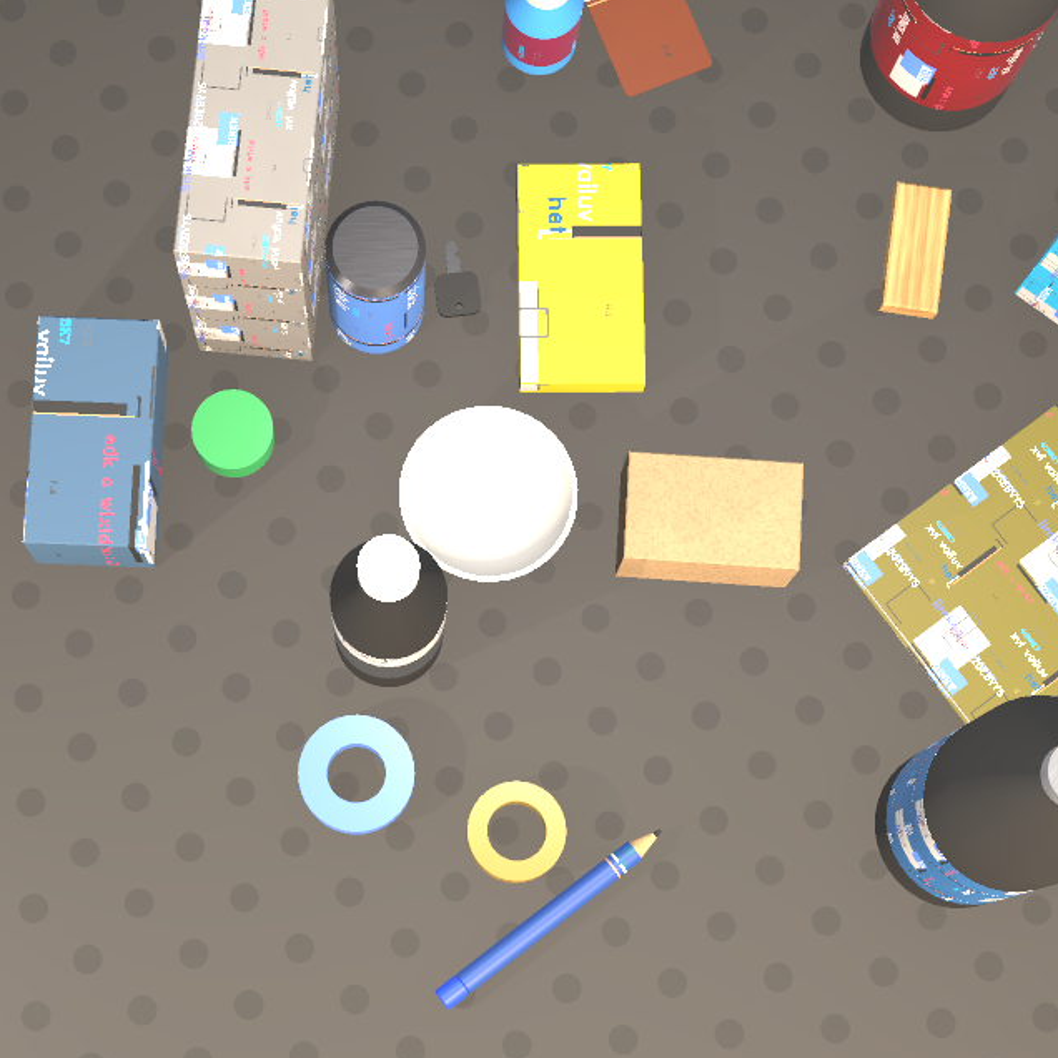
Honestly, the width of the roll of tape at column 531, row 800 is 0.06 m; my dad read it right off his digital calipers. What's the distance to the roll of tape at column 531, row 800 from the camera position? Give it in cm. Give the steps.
True span = 6.0 cm, as given
Edges: (466, 832), (564, 832)
Span in pixels = 564 - 466 = 98 px
Focal length ≈ 3030 px
Depth = focal length × true span / span in pixels = 3030 × 6.0 / 98 = 185.5 cm
